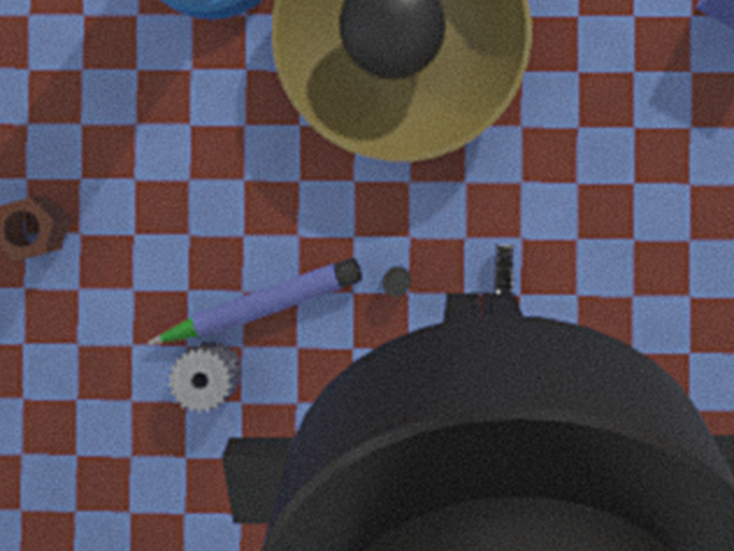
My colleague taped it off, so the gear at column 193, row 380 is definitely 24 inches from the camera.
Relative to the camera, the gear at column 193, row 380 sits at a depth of 24 inches.
